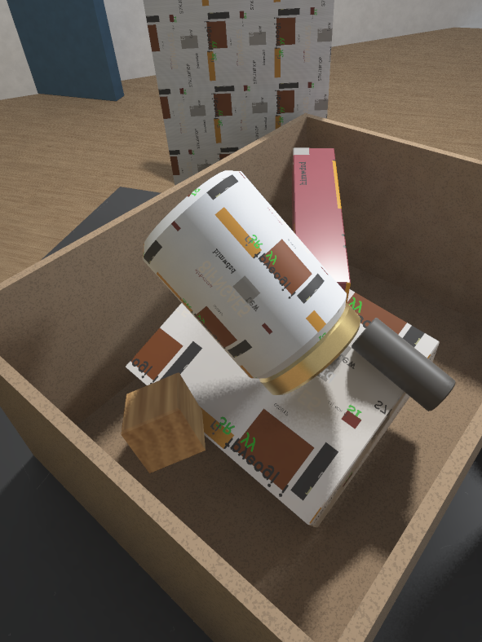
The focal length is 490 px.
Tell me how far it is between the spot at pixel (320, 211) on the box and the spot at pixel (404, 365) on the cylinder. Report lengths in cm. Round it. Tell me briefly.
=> That's roughly 15 cm.
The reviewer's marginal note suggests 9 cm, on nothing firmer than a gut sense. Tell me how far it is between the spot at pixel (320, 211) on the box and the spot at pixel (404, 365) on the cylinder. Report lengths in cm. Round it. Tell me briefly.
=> That's roughly 15 cm.
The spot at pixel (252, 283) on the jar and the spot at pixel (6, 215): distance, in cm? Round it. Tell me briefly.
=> Just about 228 cm.
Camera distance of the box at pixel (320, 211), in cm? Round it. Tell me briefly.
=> 40 cm or so.
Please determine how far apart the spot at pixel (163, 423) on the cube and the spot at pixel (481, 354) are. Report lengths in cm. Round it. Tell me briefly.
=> Straight line: 34 cm.
